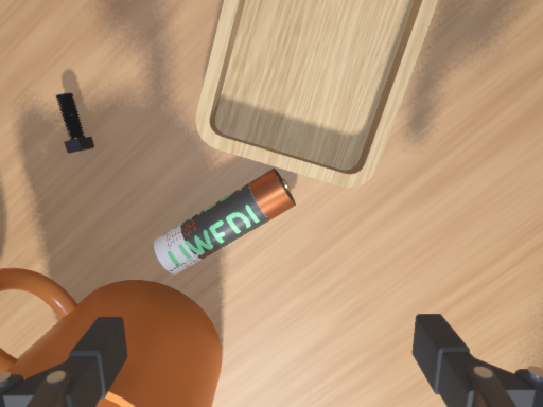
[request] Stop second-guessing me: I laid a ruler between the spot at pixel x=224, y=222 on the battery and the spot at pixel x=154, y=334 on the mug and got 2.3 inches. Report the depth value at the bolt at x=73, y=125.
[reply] 7.3 inches
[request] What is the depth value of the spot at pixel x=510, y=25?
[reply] 7 inches
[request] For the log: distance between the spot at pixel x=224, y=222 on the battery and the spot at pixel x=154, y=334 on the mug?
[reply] 2.3 inches
